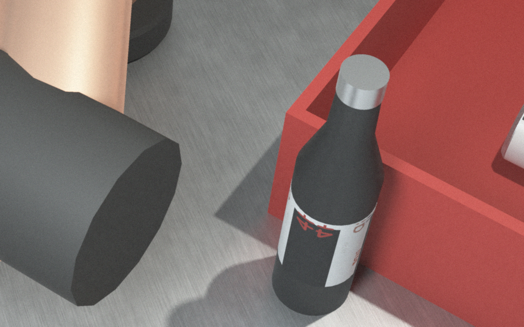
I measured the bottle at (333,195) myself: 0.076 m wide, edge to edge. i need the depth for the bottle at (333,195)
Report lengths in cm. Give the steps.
True span = 7.6 cm (as stated)
Endpoints: (293, 172), (378, 197)
Apparent span = √((378 - 293)² + (197 - 172)²) = 89 px
Focal length ≈ 1090 px
Depth = focal length × true span / apparent span = 1090 × 7.6 / 89 = 93.1 cm
